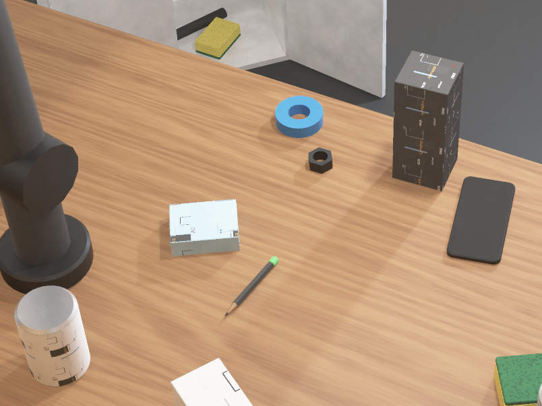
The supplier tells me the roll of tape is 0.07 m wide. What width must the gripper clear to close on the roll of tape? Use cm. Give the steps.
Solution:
True size = 7.0 cm (from the question)
Answer: 7.0 cm
